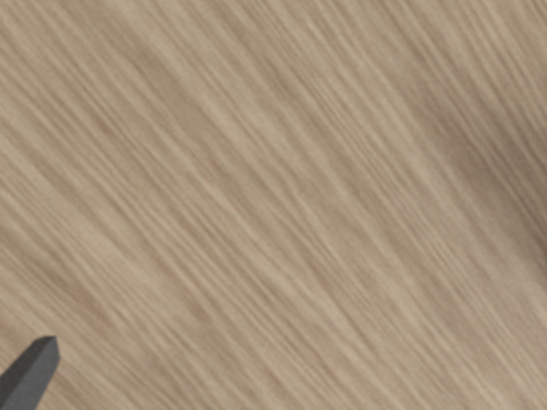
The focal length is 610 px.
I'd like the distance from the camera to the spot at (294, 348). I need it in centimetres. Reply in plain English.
Somewhere near 16.9 centimetres.
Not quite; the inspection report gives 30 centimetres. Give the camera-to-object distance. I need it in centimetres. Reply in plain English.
It's 30 centimetres away.
